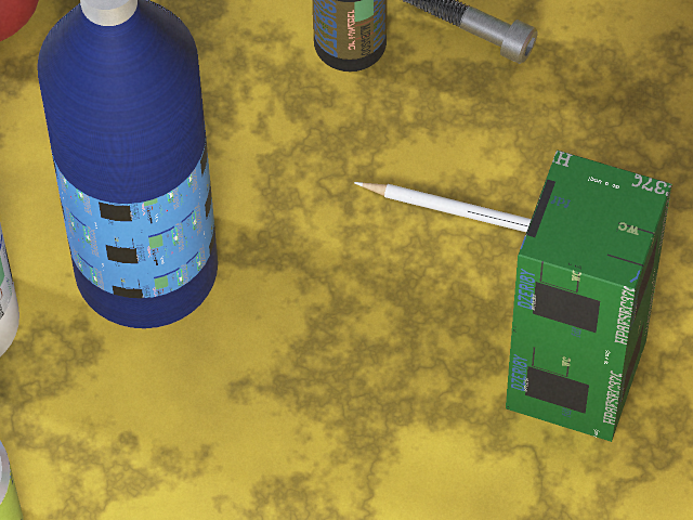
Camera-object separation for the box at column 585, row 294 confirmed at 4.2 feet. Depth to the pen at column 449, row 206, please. 4.7 feet
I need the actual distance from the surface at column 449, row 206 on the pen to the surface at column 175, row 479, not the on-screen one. 0.6 feet
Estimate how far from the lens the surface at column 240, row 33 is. 4.9 feet
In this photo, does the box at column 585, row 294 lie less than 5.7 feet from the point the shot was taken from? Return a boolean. true
